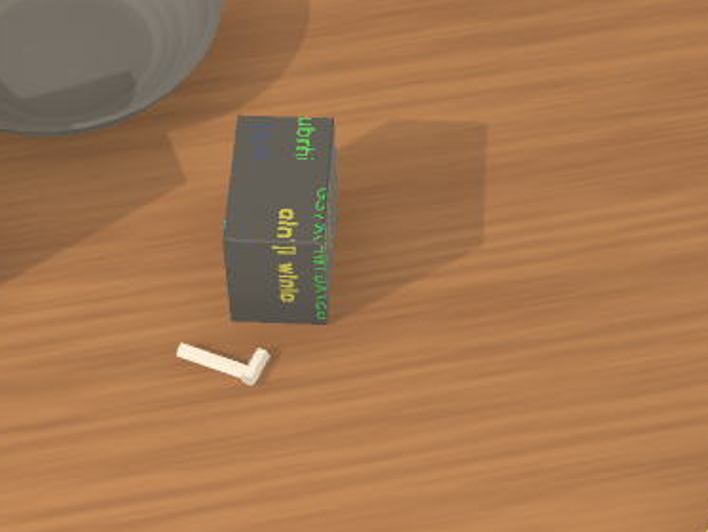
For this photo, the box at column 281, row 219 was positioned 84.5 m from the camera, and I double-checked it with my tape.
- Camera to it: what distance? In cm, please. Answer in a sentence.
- Roughly 84.5 cm. The 84.5 m figure must have the wrong number or unit.
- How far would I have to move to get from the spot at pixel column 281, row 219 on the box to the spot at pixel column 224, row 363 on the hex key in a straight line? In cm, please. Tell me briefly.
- About 6.4 cm.
